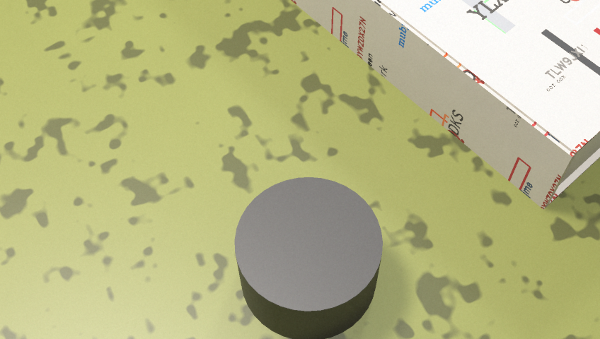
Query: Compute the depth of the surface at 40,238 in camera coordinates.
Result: The scene depth at the surface at 40,238 is 23.2 cm.
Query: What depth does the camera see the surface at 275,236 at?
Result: The surface at 275,236 has a depth from the camera of 20.7 cm.
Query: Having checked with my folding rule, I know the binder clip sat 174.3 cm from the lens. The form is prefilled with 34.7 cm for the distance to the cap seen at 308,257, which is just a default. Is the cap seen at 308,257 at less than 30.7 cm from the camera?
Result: Yes.
